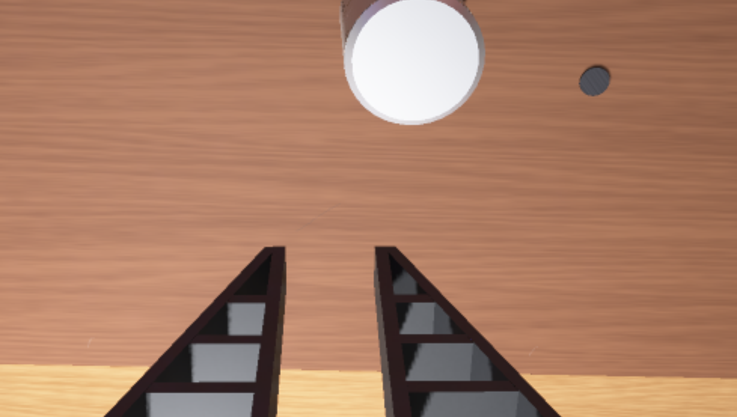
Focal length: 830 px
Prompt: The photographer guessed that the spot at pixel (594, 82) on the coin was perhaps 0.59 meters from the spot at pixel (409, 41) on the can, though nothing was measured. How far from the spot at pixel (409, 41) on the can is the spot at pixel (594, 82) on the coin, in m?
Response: 0.183 meters.

